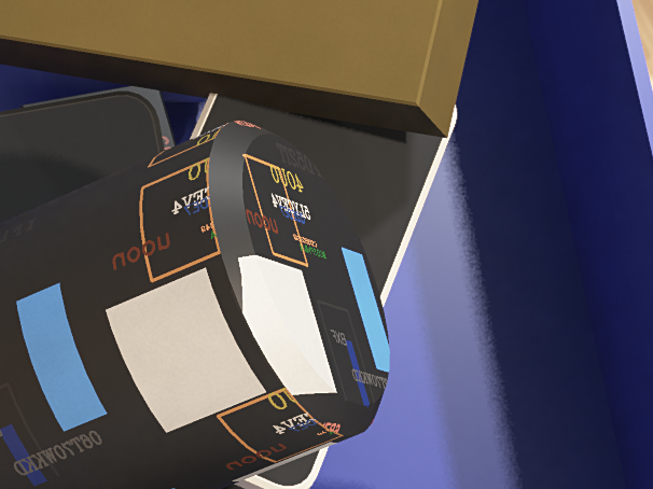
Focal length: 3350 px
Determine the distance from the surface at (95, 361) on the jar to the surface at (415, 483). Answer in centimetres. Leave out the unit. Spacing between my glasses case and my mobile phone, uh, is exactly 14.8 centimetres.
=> 21.8
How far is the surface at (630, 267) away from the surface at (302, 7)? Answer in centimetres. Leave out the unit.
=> 13.1
